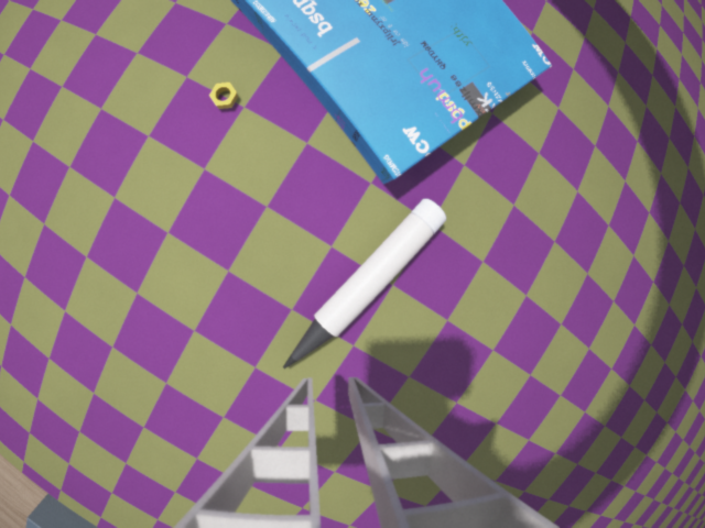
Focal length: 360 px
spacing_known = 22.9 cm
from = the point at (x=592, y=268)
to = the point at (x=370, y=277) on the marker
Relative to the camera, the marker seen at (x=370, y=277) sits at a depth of 24.9 cm.
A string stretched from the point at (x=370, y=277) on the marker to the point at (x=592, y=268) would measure 22.9 cm.
